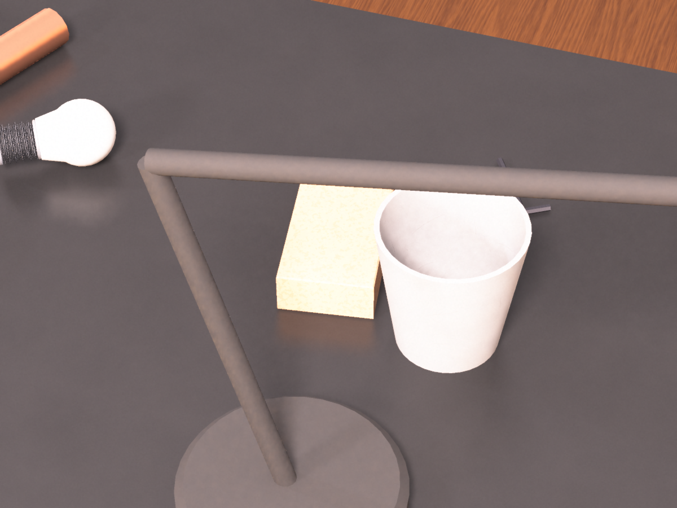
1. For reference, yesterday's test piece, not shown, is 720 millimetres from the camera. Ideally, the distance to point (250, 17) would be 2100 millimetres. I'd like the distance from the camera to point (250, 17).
Approximately 1217 millimetres
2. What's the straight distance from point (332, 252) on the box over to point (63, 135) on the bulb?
Approximately 193 millimetres
